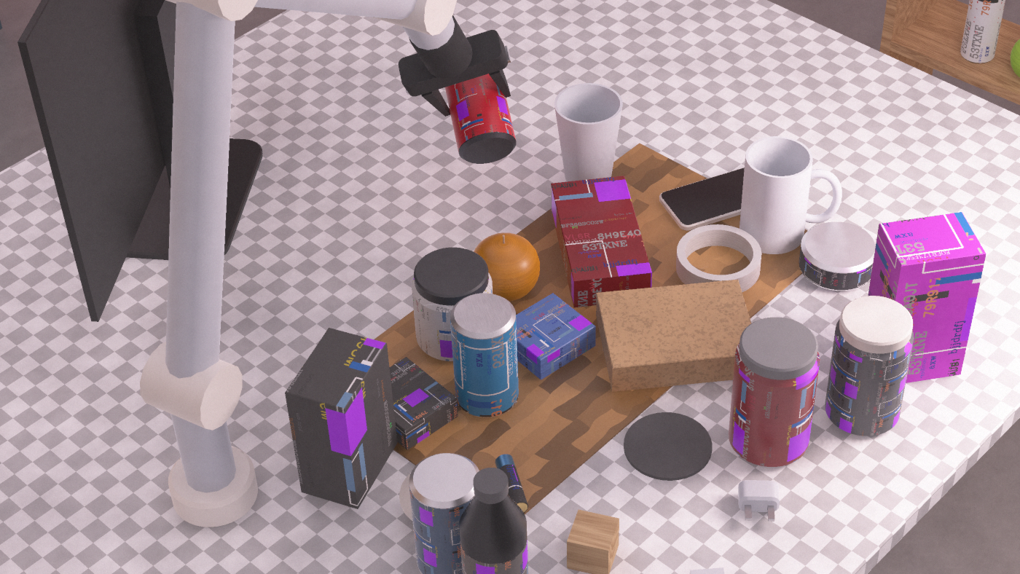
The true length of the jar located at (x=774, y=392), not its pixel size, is 0.15 m.
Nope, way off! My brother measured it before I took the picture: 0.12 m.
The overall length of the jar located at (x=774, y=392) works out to 0.12 m.
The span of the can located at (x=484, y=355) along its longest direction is 0.1 m.
